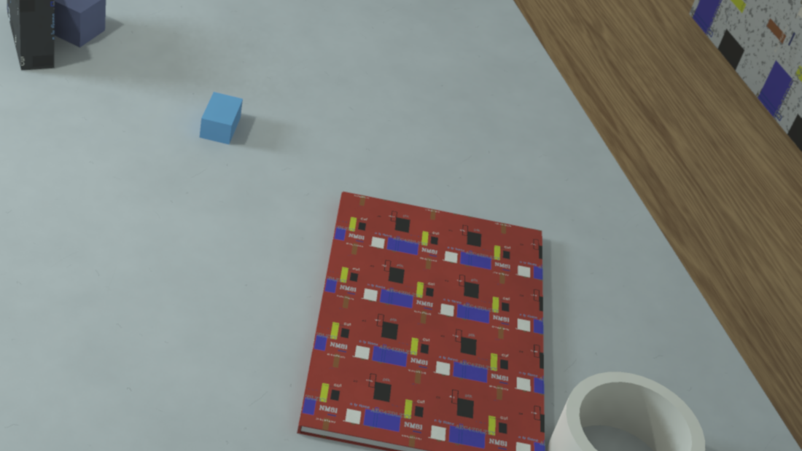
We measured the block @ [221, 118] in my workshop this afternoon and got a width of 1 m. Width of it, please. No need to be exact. Roughly 1 inch. The 1 m figure must have the wrong number or unit.
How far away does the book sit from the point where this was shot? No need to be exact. Depth: 35 inches.
